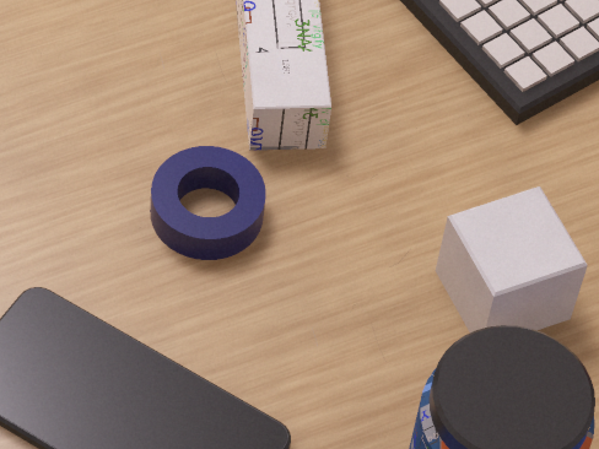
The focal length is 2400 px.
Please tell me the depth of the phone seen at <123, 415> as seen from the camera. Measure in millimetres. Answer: About 1162 mm.
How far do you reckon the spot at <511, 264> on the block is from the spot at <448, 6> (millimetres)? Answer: About 195 mm.
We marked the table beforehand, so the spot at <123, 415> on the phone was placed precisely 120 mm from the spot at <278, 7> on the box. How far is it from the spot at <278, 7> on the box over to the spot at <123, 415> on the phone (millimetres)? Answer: 120 mm.
